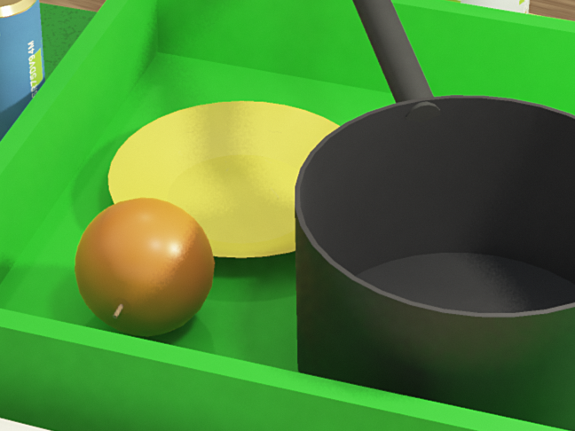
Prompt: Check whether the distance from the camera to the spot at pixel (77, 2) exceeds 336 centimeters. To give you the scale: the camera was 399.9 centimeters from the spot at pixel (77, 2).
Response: Yes

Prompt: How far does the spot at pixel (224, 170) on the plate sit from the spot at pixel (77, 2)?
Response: Approximately 236.7 centimeters

